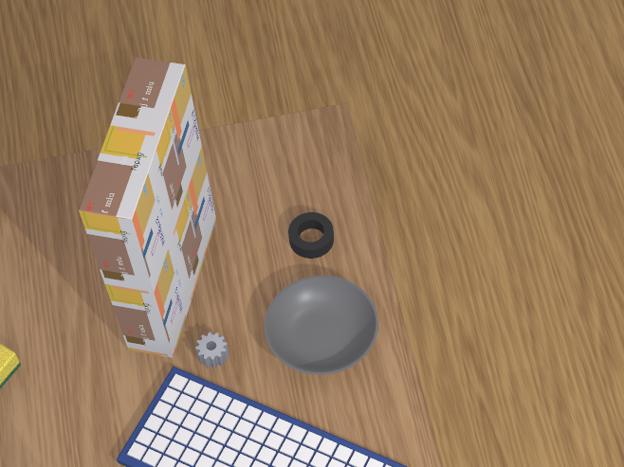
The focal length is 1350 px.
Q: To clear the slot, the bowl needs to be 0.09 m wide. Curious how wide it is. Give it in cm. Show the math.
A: Distance from the camera: about 156.1 cm
Edges: (265, 325), (377, 325)
Size in the image = 377 - 265 = 112 px
Actual size = distance from the camera * size in the image / focal length = 156.1 * 112 / 1350 = 13.0 cm
